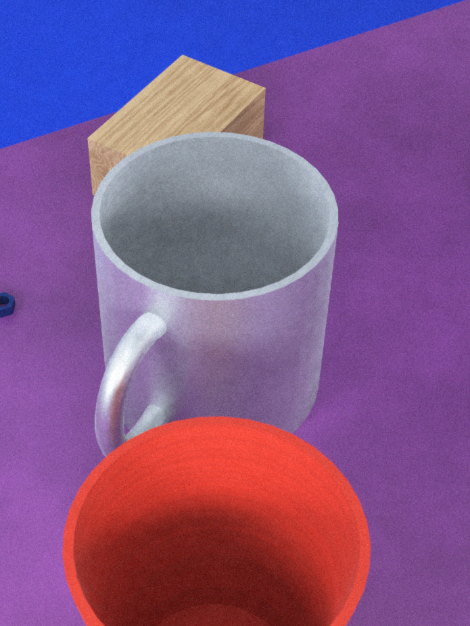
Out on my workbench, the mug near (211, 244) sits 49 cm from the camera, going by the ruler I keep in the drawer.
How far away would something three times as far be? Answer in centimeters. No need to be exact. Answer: 147
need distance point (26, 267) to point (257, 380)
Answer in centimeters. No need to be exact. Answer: 15
